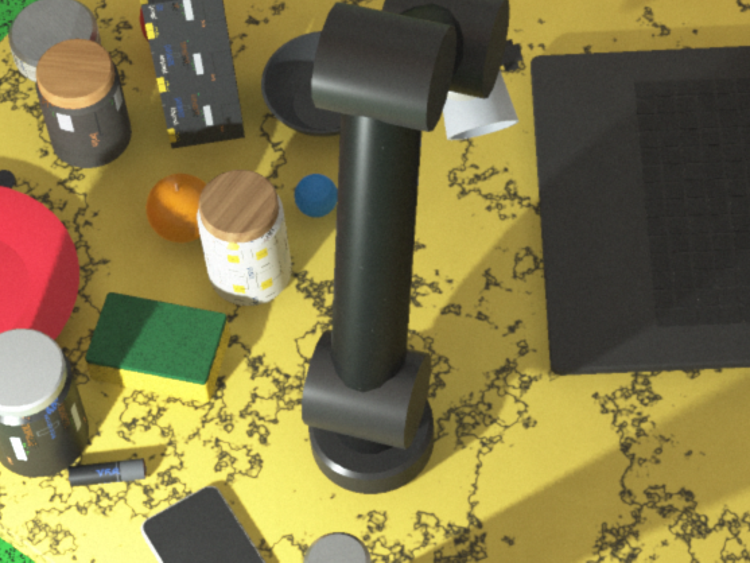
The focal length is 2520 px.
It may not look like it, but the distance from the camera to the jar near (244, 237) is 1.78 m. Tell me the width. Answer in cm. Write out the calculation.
Distance from the camera ≈ 178.0 cm (given)
Endpoints: (203, 244), (285, 230)
Span in the image = sqrt((285 - 203)^2 + (244 - 230)^2) = 83 px
Actual span = distance from the camera * span in the image / focal length = 178.0 * 83 / 2520 = 5.9 cm
